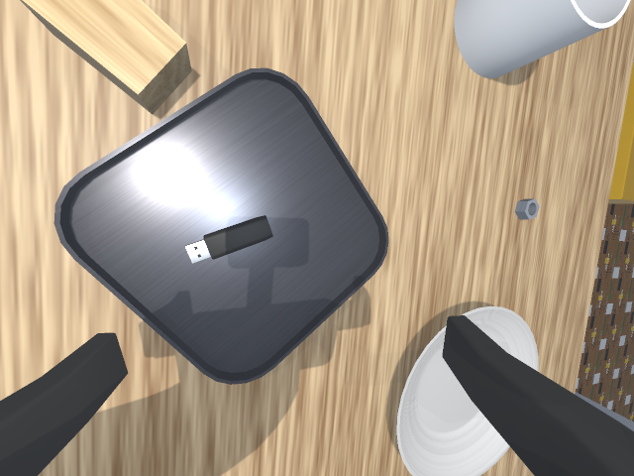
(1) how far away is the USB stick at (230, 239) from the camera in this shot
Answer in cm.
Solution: 17.3 cm
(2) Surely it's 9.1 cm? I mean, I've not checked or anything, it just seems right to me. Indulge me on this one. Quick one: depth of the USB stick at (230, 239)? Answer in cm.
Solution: 17.3 cm
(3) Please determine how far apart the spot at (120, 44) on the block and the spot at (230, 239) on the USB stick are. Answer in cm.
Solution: 11 cm
